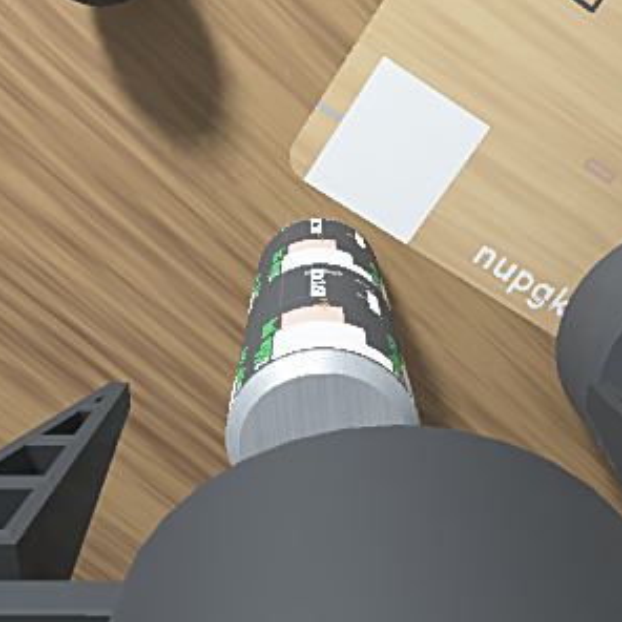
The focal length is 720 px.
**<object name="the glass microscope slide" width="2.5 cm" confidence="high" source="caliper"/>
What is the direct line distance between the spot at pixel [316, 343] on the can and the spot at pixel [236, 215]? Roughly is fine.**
13 cm

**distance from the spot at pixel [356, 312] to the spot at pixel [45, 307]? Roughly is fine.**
17 cm

